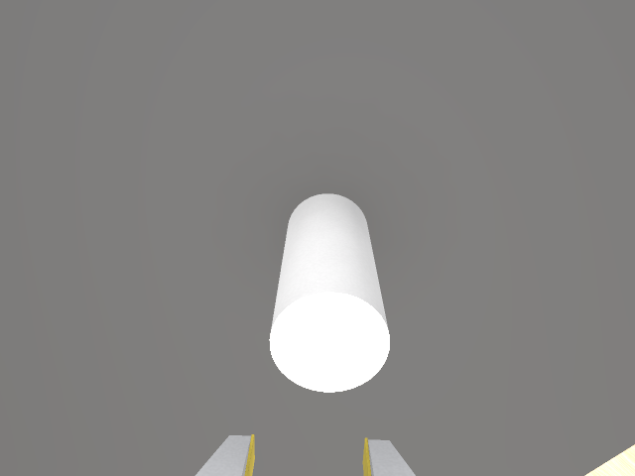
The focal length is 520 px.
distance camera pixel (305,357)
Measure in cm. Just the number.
13
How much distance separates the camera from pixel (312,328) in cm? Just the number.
12.7
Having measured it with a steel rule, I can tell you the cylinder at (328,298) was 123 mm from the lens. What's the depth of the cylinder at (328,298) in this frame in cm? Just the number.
12.3
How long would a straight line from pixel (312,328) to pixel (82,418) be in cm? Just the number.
15.9
